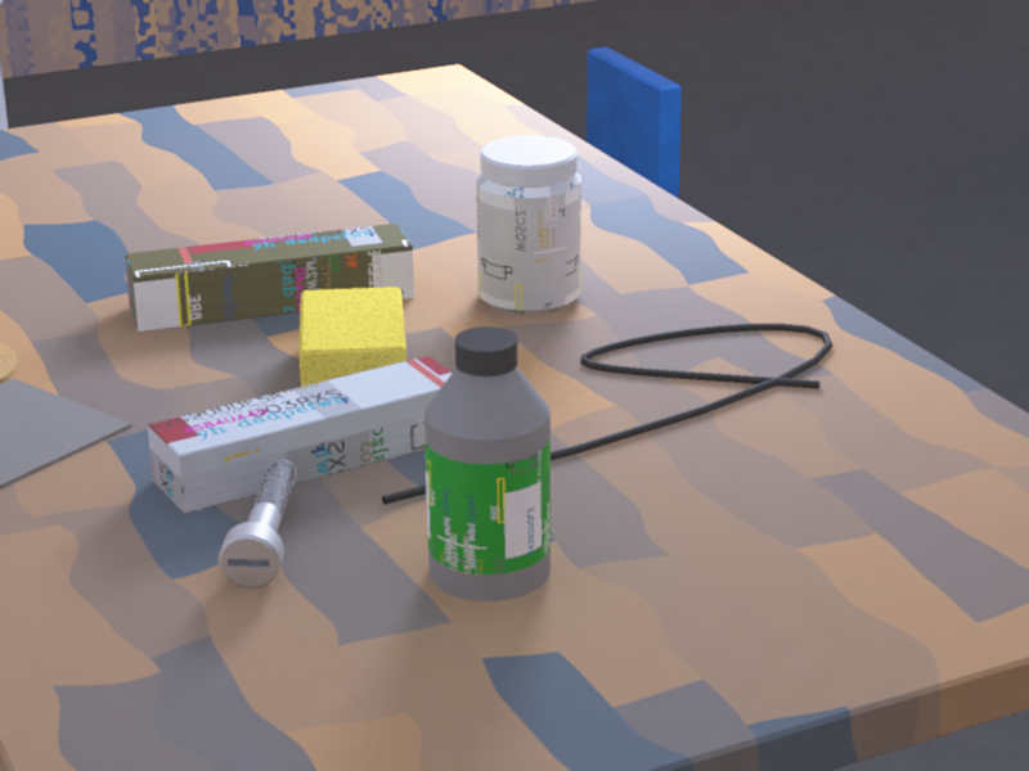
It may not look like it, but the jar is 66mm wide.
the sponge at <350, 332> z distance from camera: 1245mm
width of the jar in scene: 66mm
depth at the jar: 1327mm
